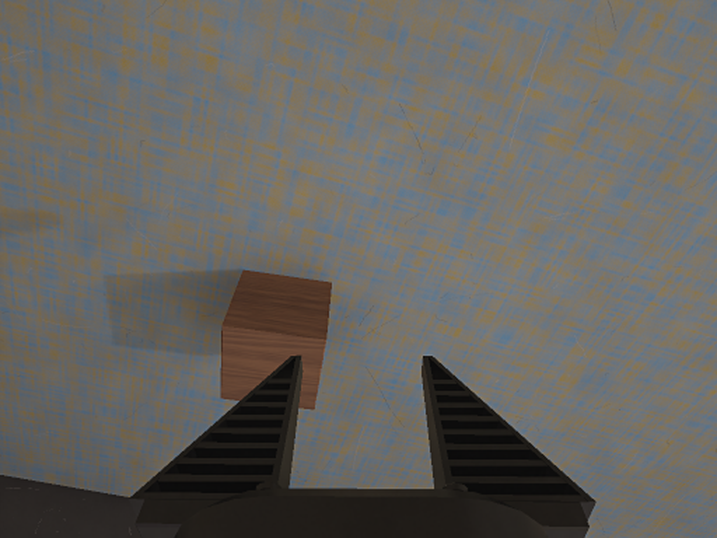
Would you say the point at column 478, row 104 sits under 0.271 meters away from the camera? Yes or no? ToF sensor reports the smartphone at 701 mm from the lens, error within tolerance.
yes

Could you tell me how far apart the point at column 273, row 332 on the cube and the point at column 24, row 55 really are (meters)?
roughly 0.149 meters

